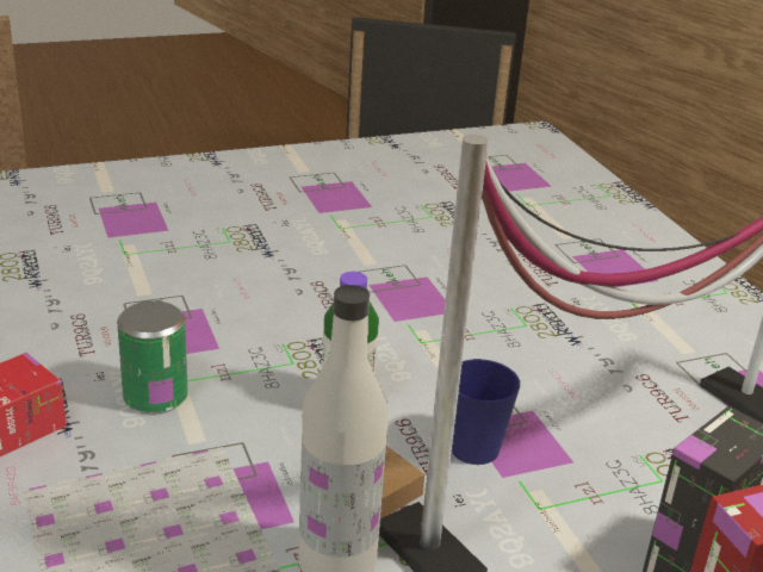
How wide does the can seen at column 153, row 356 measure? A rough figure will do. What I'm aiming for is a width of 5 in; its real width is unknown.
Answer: Roughly 3 in
